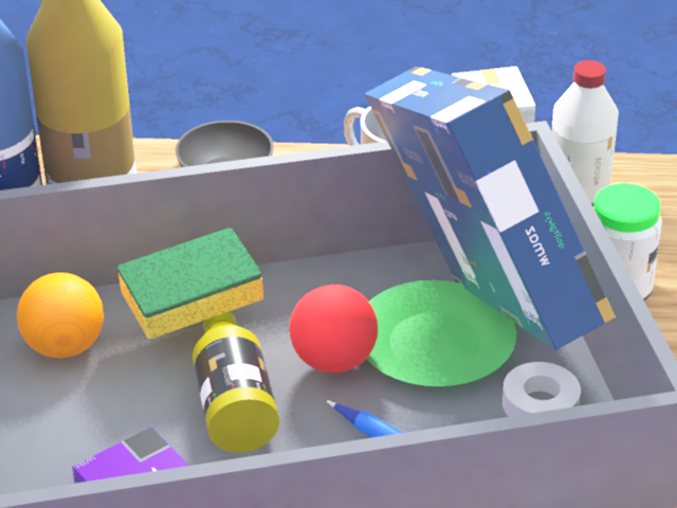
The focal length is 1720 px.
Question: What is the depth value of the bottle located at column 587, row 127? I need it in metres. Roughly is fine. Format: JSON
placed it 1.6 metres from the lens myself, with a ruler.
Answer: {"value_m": 1.6}

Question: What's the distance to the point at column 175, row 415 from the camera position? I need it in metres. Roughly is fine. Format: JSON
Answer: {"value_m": 1.5}

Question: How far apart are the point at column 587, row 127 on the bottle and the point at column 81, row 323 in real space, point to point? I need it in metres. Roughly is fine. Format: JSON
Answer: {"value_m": 0.5}

